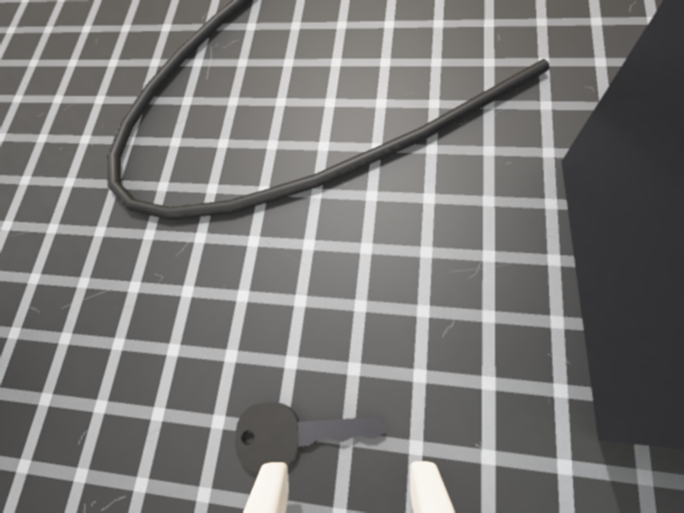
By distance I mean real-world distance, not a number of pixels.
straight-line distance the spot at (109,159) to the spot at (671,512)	21 centimeters
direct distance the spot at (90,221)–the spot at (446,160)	13 centimeters
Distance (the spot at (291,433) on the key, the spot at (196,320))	5 centimeters
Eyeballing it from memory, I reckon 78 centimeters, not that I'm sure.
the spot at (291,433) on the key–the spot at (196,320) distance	5 centimeters
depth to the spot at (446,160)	15 centimeters
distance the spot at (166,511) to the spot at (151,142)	13 centimeters
